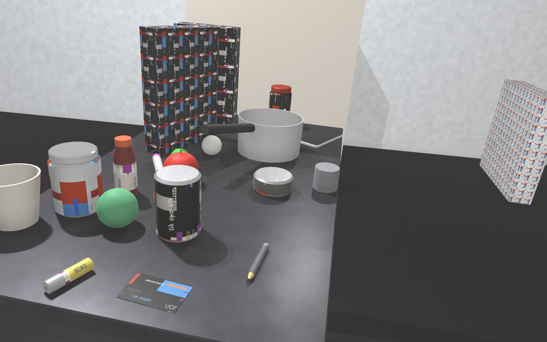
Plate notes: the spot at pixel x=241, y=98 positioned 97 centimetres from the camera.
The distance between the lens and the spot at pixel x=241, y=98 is 97 centimetres.
